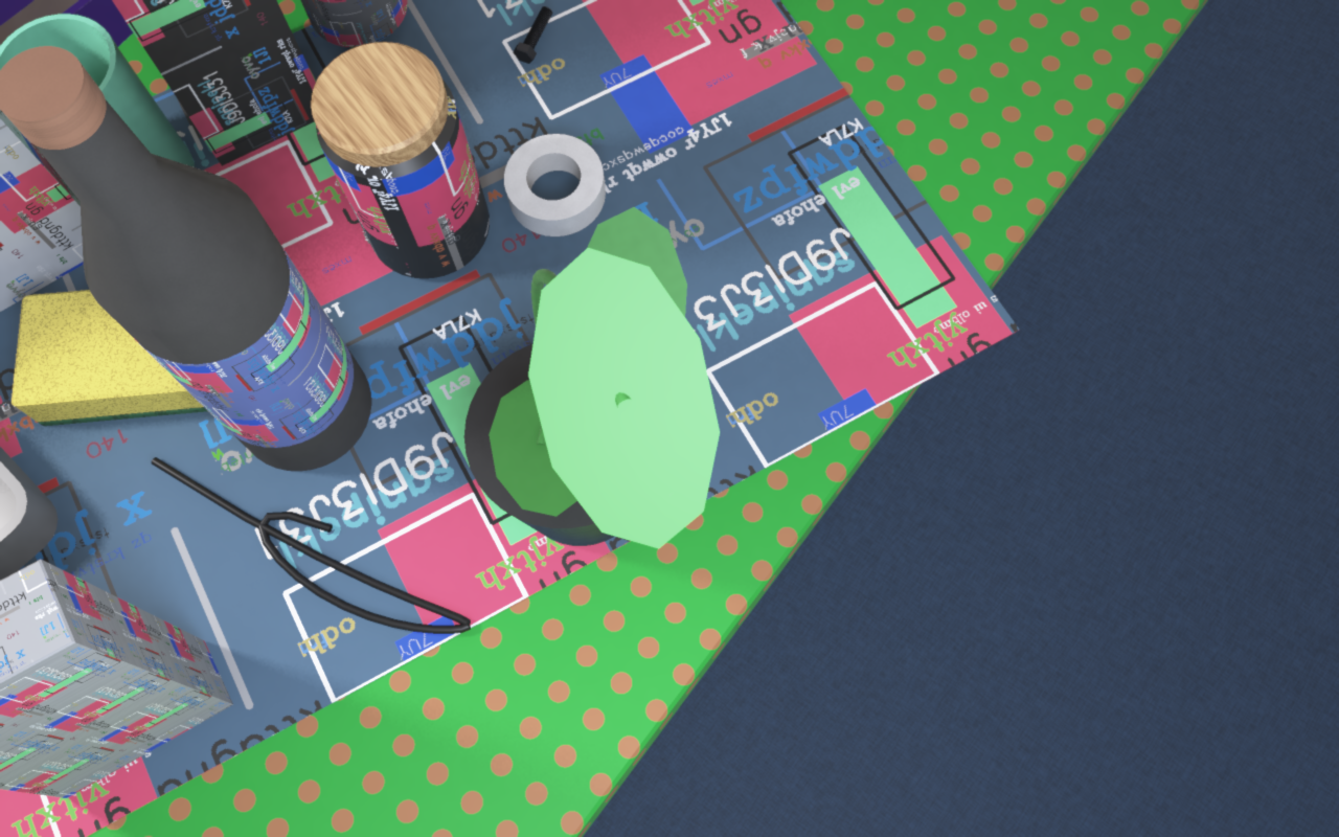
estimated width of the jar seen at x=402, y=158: 2.7 inches
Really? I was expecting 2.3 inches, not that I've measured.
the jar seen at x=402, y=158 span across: 2.7 inches
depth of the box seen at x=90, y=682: 20.4 inches
